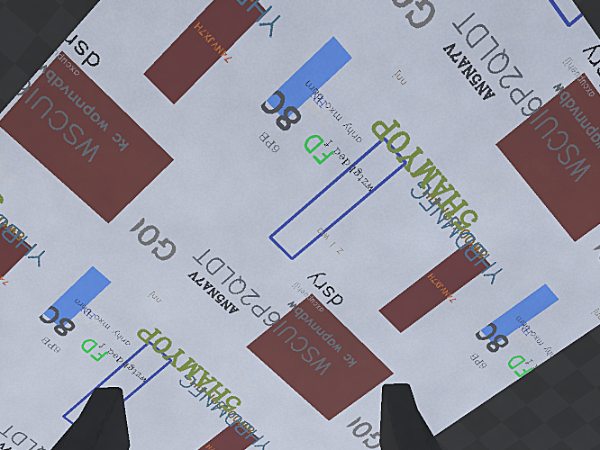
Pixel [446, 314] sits 211 millimetres from the camera.
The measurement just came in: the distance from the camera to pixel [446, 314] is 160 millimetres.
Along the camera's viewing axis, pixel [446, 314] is 160 millimetres out.
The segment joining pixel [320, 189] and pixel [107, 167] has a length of 58 millimetres.
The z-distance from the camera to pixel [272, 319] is 161 millimetres.
